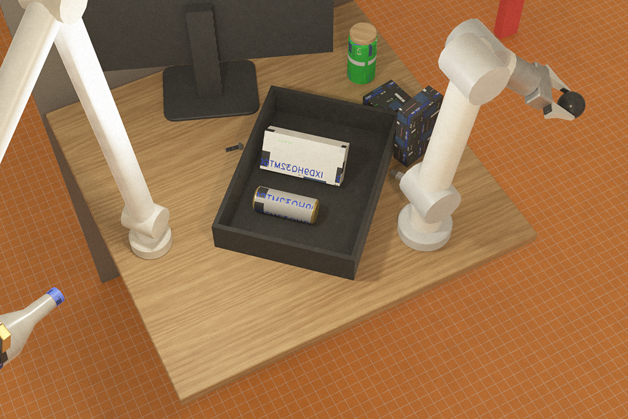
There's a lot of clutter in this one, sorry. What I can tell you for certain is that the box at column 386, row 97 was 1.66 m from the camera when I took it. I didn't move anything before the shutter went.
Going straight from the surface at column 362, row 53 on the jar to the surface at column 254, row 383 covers 0.77 m.
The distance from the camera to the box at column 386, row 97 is 1.66 m.
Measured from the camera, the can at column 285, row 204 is 1.51 m away.
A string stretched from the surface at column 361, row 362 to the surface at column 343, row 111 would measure 0.66 m.
